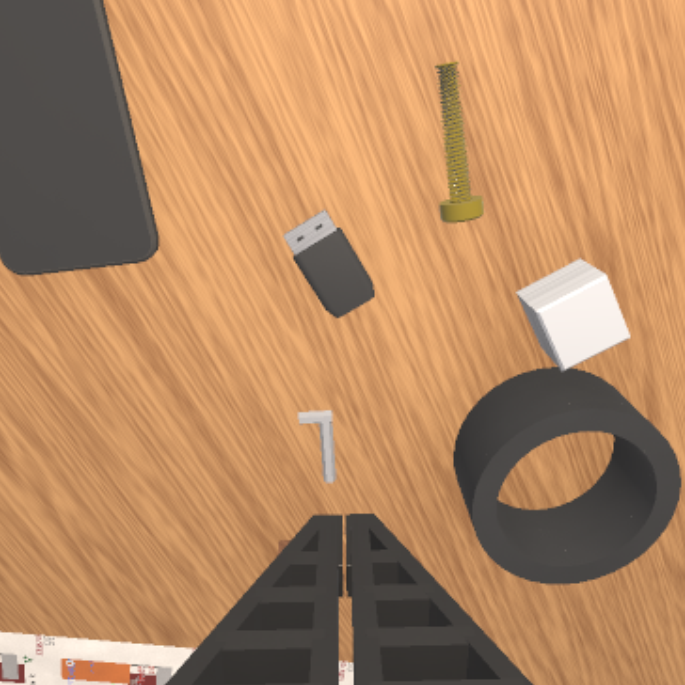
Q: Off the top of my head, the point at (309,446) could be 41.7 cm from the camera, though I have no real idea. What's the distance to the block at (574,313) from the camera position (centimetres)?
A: around 27.2 cm
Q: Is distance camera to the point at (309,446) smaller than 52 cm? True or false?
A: true
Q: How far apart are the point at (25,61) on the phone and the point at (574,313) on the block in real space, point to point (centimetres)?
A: around 24.6 cm
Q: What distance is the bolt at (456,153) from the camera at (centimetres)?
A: around 26.8 cm
